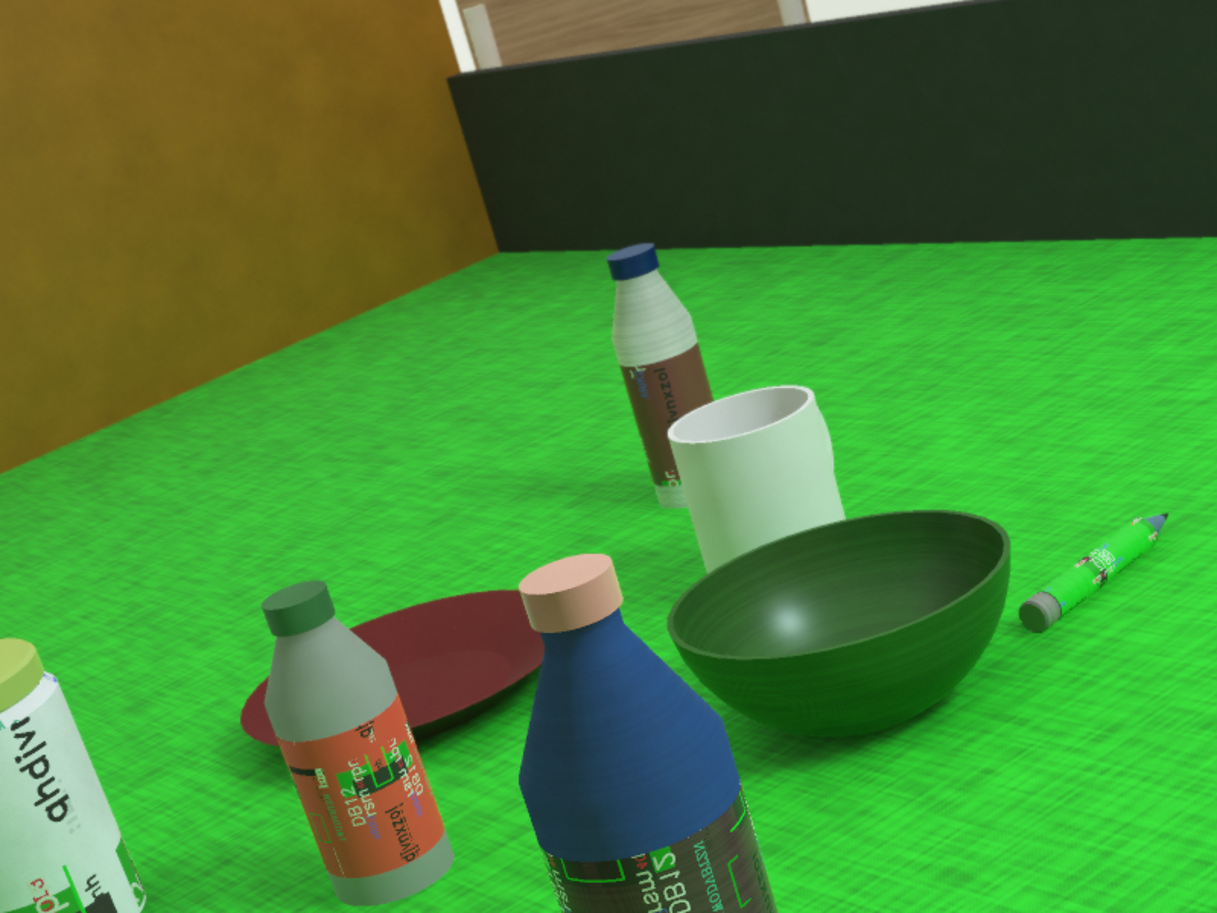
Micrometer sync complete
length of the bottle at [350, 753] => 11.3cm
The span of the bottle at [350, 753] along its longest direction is 11.3cm.
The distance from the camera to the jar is 76.3cm.
